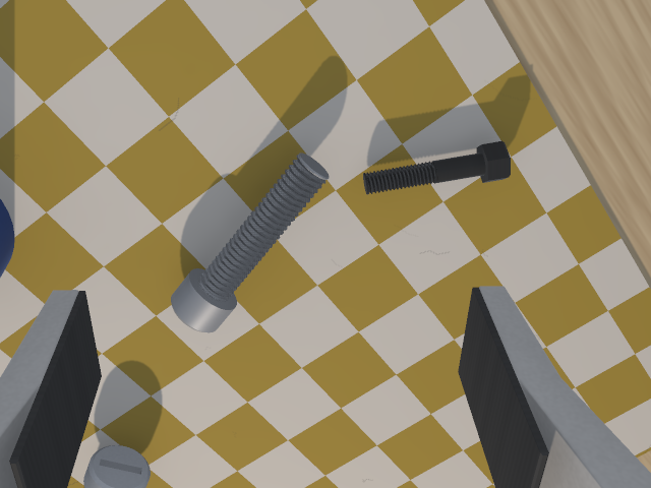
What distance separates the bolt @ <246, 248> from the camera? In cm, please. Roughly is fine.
18cm
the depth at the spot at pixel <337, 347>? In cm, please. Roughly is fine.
21cm
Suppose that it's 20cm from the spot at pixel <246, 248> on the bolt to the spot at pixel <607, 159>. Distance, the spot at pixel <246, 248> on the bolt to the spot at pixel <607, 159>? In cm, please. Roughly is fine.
20cm
